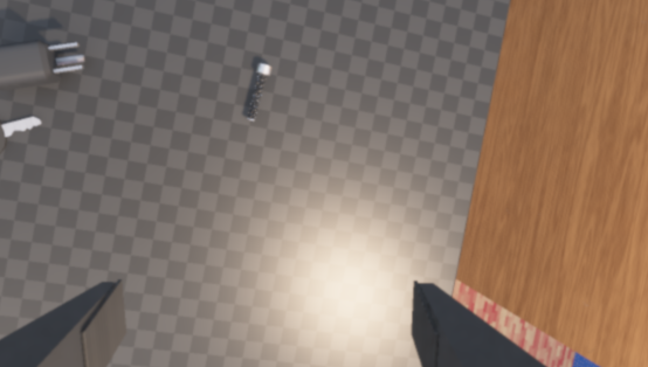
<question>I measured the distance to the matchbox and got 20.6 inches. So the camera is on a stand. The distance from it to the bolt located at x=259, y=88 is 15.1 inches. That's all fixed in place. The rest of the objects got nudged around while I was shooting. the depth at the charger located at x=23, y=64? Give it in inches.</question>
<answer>In camera coordinates, the charger located at x=23, y=64 has a depth of 12.5 inches.</answer>
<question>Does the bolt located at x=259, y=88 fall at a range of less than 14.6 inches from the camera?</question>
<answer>No</answer>
